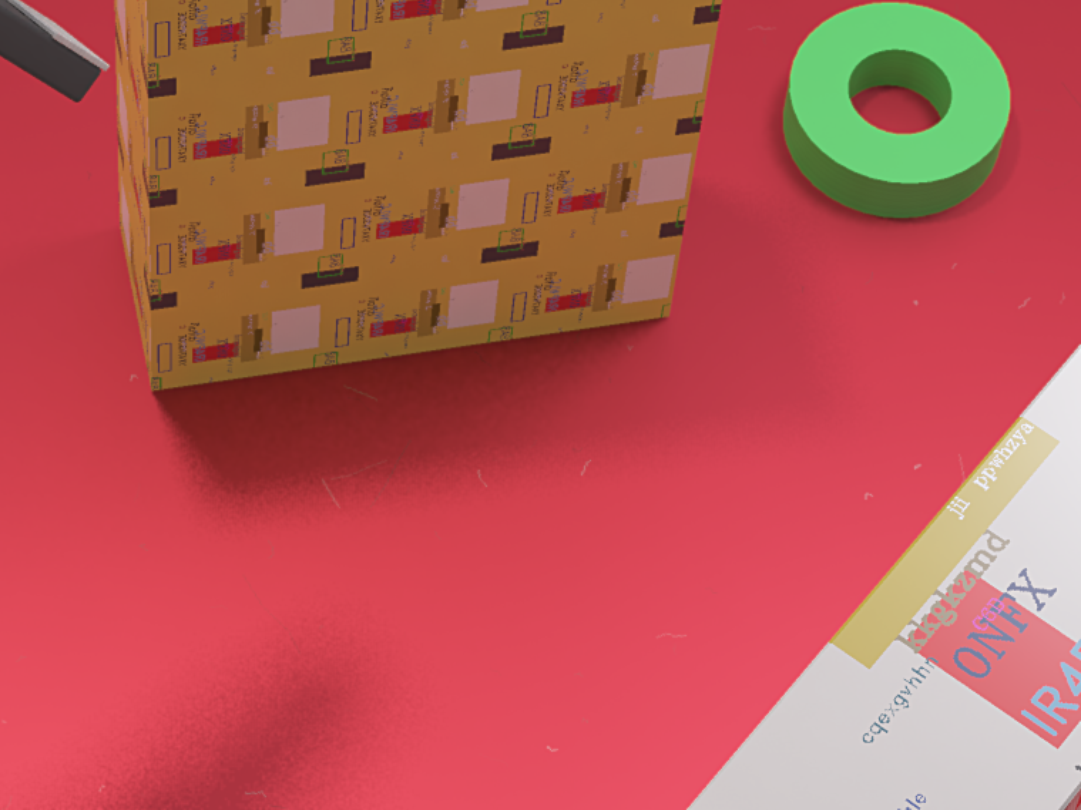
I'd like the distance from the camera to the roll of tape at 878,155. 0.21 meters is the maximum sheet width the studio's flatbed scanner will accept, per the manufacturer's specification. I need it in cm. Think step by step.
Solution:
True span: about 6.7 cm
Opposite edges: (789, 86), (1003, 134)
Span in pixels = sqrt((1003 - 789)^2 + (134 - 86)^2) = 219 px
Focal length: about 4530 px
Distance from the camera = focal length * true span / span in pixels = 4530 * 6.7 / 219 = 138.6 cm
